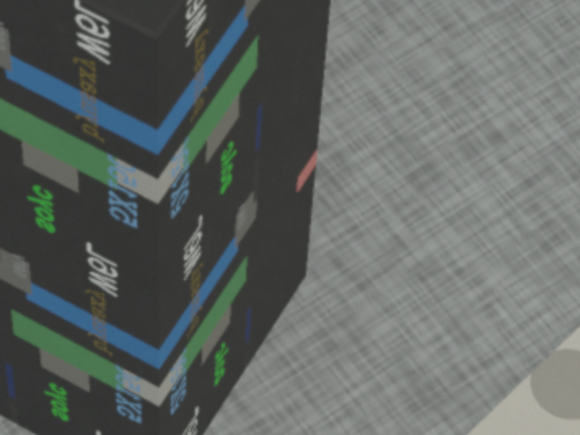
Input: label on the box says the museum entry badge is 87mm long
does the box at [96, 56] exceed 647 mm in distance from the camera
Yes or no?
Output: No.
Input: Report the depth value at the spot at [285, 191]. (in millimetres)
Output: The spot at [285, 191] sits about 640 mm away.
